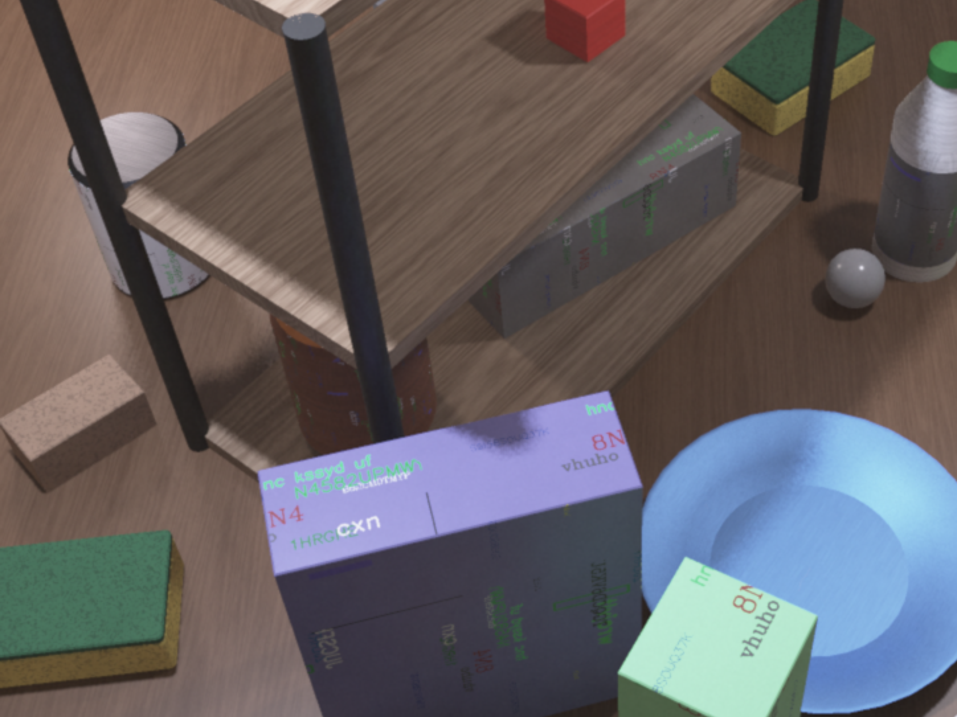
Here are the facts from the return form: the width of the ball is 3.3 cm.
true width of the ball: 3.3 cm
